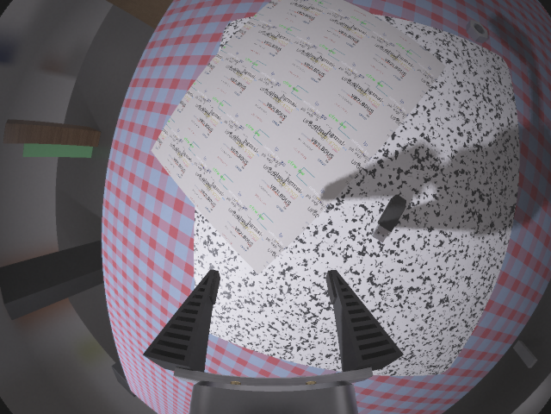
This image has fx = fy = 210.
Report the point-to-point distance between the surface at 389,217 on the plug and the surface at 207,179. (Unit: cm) 18.3 cm
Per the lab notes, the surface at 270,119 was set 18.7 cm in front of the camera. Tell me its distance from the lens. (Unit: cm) 18.7 cm
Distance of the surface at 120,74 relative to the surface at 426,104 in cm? 259.7 cm
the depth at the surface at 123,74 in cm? 144.3 cm
